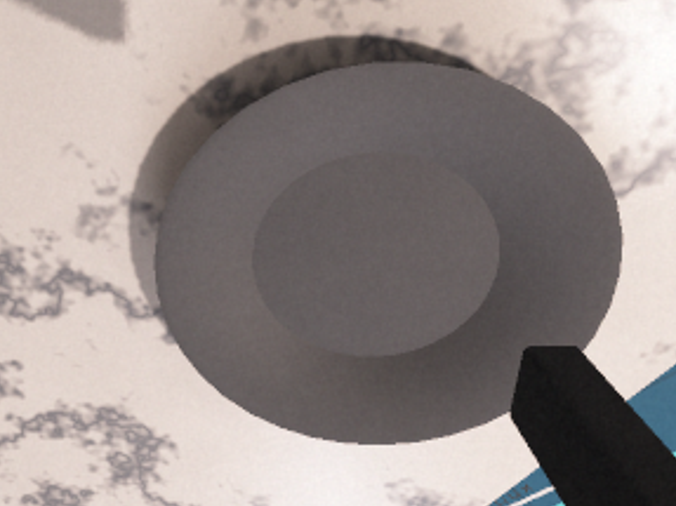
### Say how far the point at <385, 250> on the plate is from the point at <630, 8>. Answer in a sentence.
The distance is about 11 cm.

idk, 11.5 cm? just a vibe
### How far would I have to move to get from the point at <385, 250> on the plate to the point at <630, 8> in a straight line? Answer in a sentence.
It's about 11 cm.

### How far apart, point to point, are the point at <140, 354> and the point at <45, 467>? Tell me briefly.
Around 9.1 cm, point to point.

